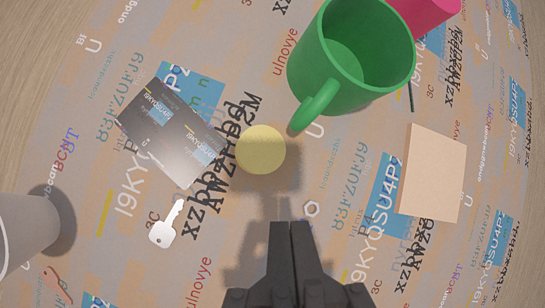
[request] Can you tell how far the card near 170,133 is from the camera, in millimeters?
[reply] 214 mm
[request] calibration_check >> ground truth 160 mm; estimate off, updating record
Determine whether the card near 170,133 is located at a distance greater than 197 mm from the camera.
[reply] no
